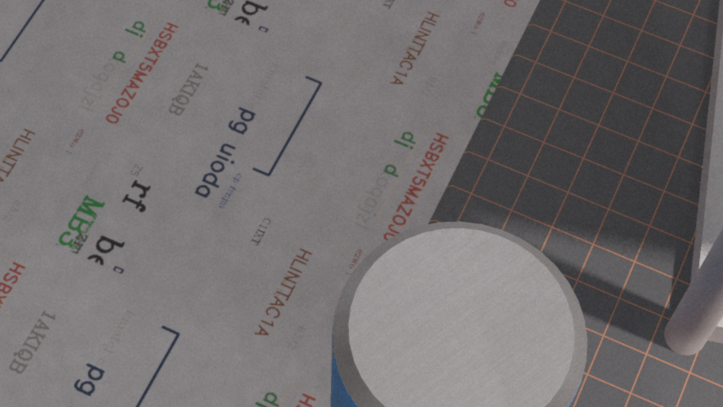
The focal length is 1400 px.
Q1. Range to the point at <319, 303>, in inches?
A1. About 48.7 inches.

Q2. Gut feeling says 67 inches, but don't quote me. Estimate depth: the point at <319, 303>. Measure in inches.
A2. 48.7 inches from the camera.

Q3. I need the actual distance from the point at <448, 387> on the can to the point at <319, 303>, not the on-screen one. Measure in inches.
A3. I'd say 35.1 inches.

